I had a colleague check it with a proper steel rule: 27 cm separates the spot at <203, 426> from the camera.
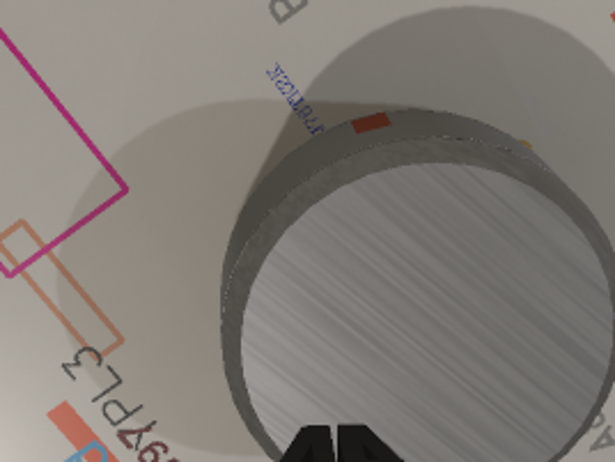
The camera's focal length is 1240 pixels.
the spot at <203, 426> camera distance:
27 cm
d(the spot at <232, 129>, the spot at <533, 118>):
6 cm
